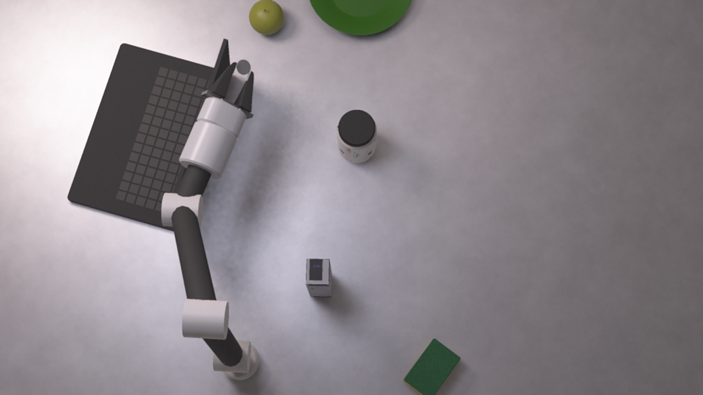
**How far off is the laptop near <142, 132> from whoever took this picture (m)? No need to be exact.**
2.1

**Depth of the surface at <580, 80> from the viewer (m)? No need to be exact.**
2.1

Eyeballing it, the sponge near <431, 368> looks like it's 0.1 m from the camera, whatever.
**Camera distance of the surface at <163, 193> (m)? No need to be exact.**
2

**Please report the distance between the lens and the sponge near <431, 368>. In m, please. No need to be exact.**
1.9

